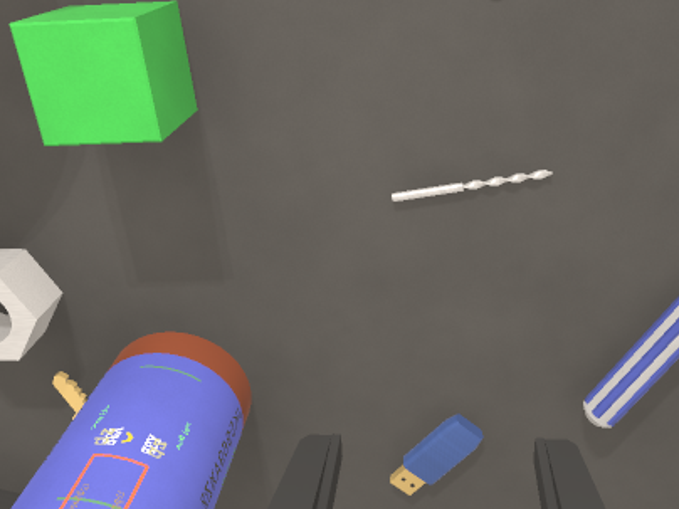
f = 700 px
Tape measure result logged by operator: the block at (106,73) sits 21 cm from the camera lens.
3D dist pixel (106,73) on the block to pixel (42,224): 9 cm
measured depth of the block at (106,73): 21 cm
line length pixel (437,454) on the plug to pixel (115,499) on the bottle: 13 cm
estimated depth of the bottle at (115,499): 22 cm
